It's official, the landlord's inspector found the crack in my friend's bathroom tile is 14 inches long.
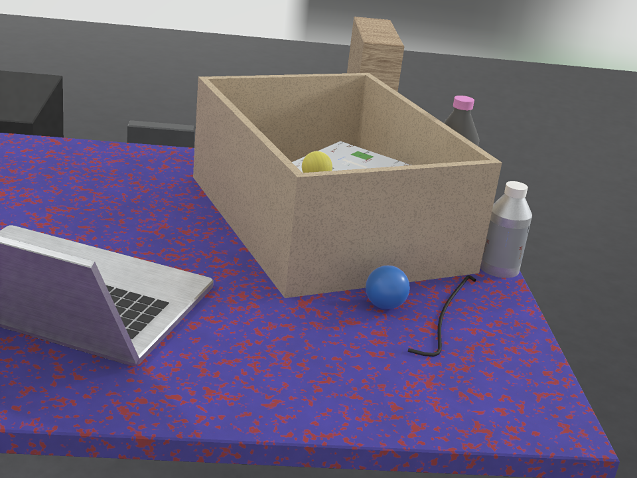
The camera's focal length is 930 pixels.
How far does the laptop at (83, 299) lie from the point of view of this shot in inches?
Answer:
37 inches
